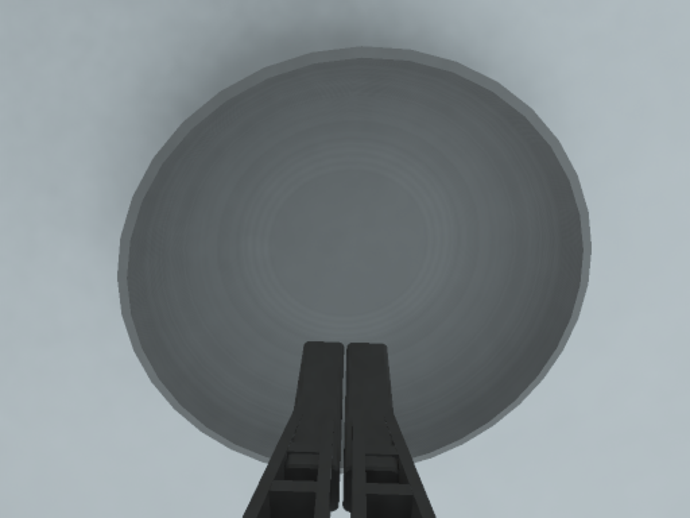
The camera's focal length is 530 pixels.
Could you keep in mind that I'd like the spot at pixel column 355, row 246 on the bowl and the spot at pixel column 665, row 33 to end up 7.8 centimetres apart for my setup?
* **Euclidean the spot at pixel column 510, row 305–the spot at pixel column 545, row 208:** 4.6 centimetres
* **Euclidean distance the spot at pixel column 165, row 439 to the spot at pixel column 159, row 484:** 3.1 centimetres
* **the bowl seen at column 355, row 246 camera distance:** 22.2 centimetres
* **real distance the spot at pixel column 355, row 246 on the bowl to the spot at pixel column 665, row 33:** 14.5 centimetres
